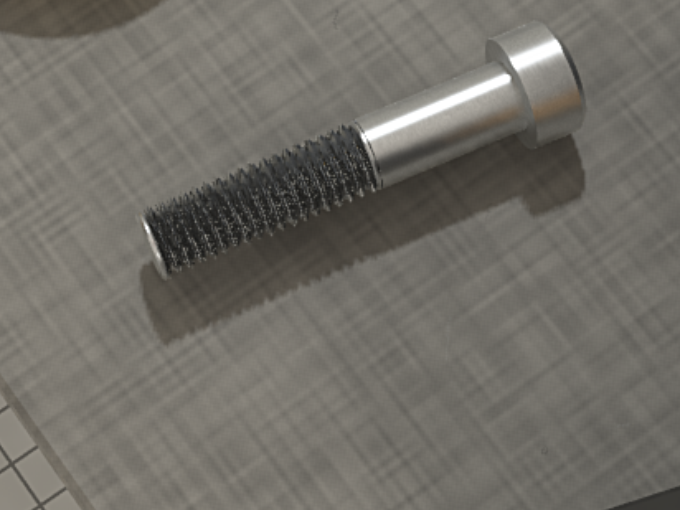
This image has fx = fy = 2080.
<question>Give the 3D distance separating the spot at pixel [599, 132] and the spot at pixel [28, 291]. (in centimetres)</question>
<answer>15.8cm.</answer>
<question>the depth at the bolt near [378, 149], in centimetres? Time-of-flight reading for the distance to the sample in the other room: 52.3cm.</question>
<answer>53.2cm.</answer>
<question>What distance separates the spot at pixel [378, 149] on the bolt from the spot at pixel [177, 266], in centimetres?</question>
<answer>6cm.</answer>
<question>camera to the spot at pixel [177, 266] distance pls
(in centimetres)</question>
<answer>53.5cm.</answer>
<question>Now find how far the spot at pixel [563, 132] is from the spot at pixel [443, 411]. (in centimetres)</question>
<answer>7.9cm.</answer>
